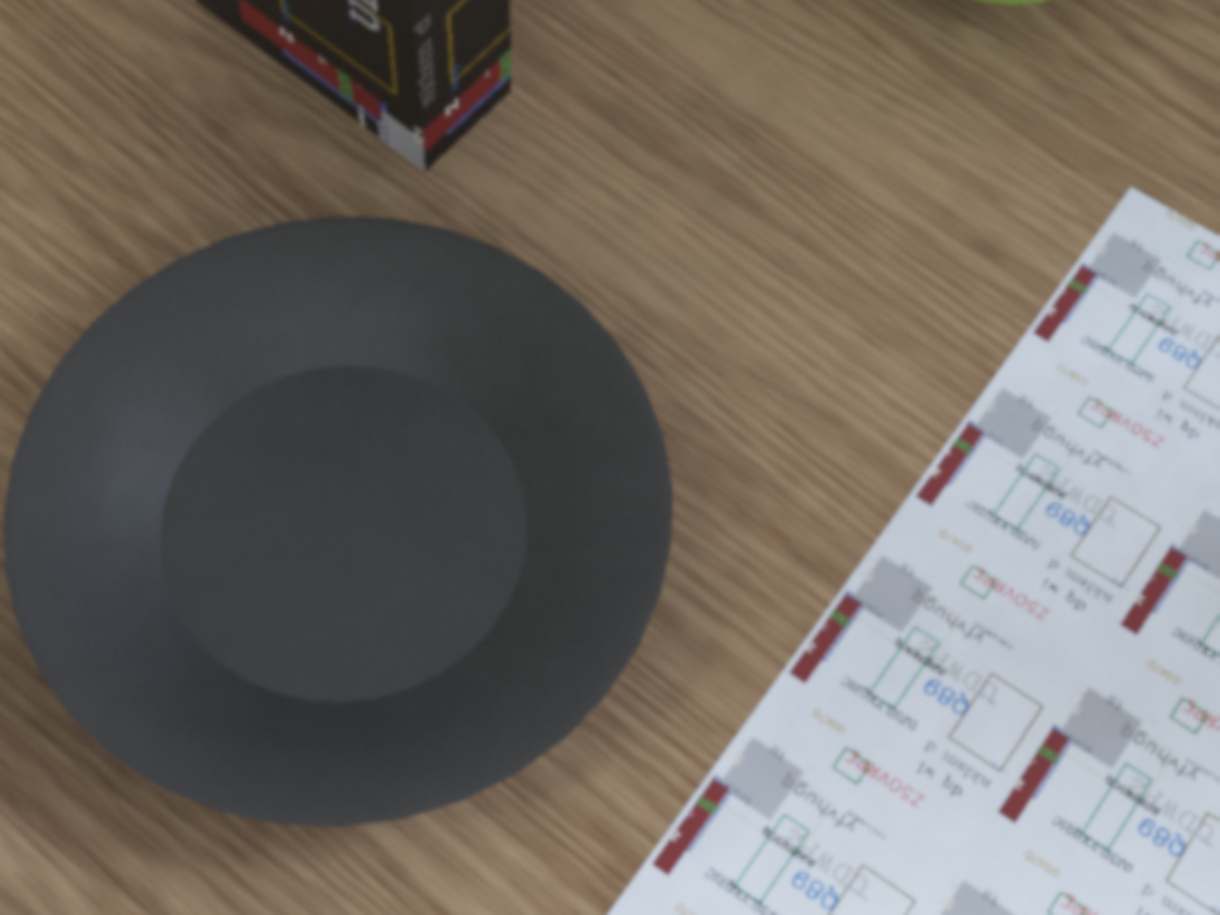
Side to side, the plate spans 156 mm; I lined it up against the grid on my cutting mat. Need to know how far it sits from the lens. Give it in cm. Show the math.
Physical size ~ 15.6 cm (as stated)
Edge pixels: (3, 521), (671, 521)
Apparent size = 671 - 3 = 668 px
Focal length ~ 2170 px
Depth = focal length * physical size / apparent size = 2170 * 15.6 / 668 = 50.7 cm
